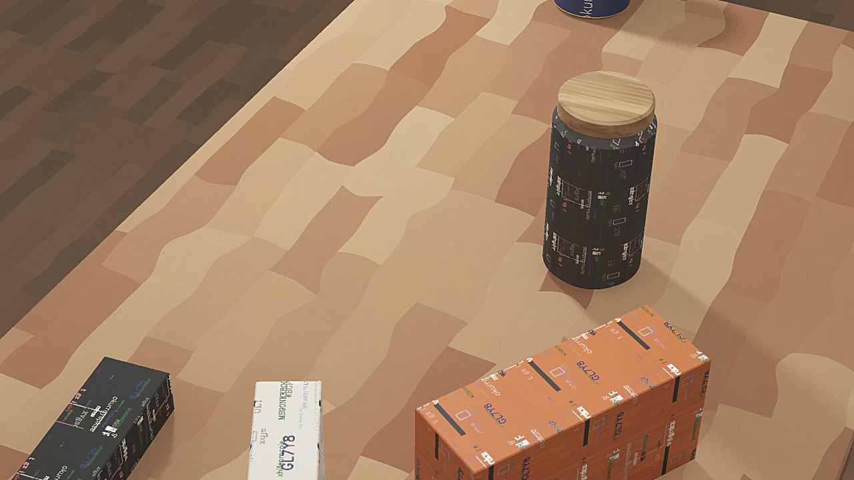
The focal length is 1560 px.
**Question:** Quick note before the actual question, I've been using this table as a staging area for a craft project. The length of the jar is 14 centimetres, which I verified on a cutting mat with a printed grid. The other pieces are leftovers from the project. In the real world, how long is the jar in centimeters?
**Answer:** 14

